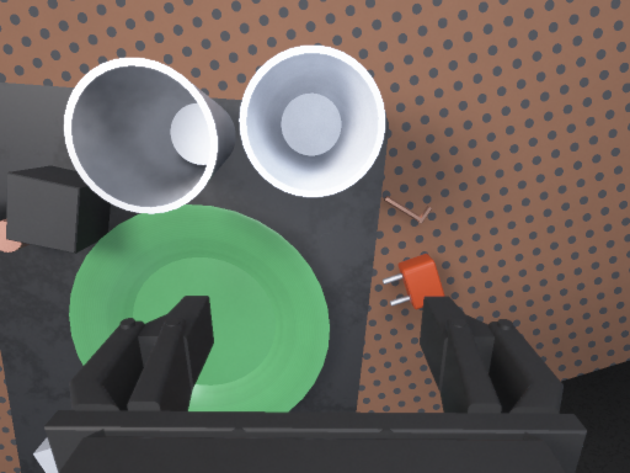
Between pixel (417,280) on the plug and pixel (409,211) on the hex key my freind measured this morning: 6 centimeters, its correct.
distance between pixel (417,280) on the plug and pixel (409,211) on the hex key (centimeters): 6
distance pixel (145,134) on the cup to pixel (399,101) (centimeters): 19.8
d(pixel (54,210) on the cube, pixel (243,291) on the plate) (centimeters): 16
